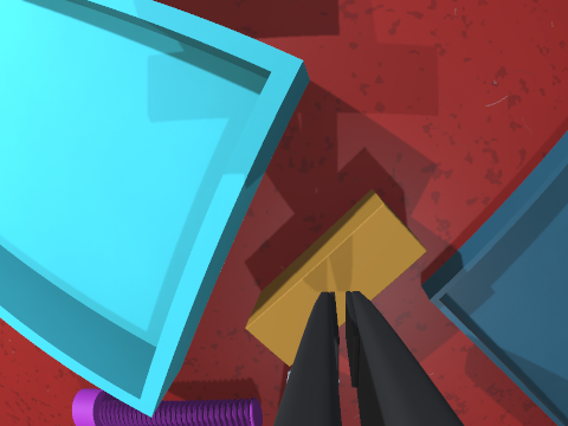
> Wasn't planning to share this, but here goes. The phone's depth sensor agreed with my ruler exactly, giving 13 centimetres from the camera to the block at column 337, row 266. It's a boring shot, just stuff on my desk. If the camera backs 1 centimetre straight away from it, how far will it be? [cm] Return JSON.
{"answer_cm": 14}
